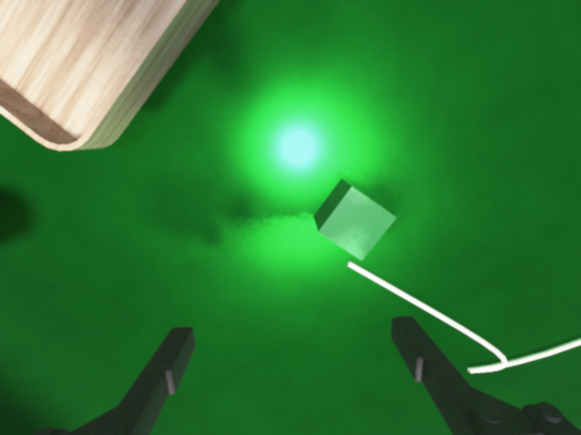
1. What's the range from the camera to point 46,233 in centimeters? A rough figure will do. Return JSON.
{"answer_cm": 19}
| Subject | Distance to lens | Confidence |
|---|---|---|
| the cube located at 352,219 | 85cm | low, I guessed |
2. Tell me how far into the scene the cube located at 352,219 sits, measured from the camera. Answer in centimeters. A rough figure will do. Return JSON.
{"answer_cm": 15}
